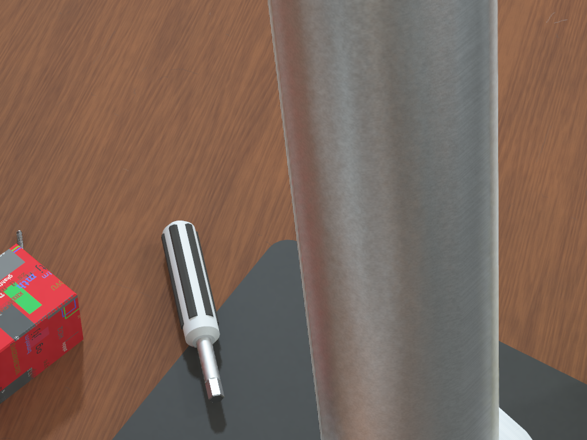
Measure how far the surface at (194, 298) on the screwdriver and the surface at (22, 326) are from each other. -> About 3.5 inches.
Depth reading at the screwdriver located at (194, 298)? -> About 31.8 inches.
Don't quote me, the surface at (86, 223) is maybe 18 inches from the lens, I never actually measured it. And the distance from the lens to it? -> About 33.9 inches.
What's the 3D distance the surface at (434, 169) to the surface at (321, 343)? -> About 3.6 inches.
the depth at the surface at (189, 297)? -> About 31.8 inches.
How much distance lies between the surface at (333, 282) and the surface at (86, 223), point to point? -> About 15.2 inches.
